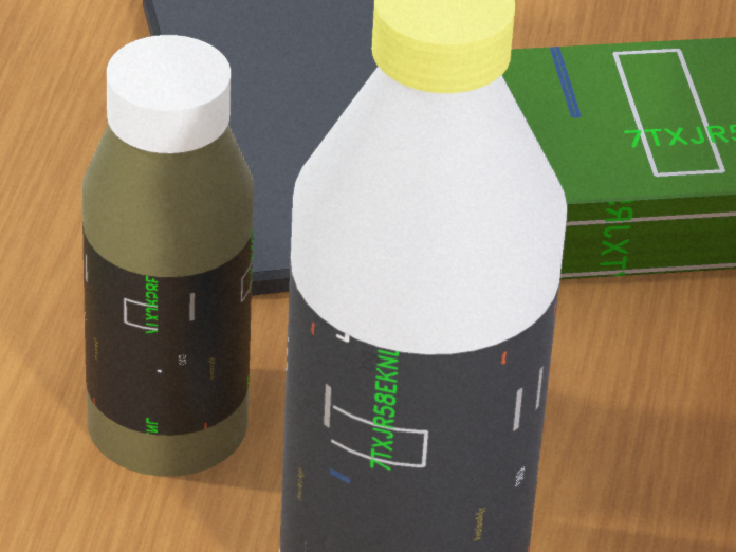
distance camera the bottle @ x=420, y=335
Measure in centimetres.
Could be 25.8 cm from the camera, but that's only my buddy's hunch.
roughly 67.9 centimeters
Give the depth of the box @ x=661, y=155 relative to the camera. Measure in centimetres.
roughly 86.7 centimeters
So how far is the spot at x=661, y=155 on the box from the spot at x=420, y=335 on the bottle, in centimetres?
roughly 20.6 centimeters
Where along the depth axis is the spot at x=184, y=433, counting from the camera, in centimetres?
roughly 79.4 centimeters
